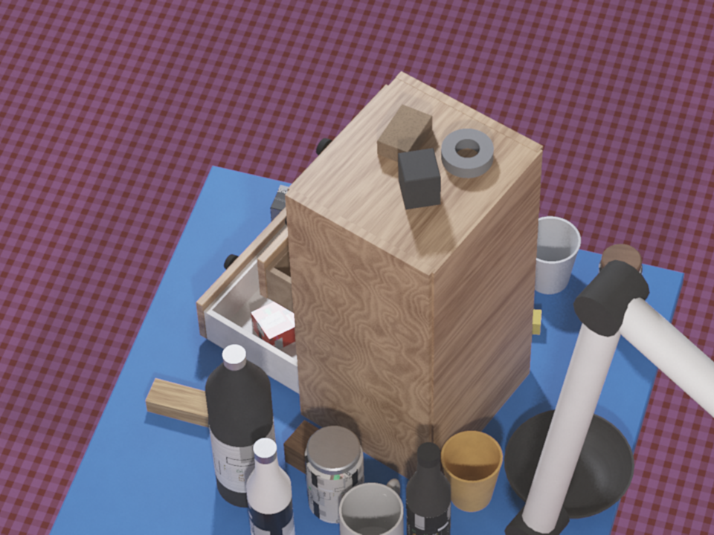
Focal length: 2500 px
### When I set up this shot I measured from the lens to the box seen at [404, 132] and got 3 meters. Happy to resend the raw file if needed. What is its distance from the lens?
The depth is 3 meters.

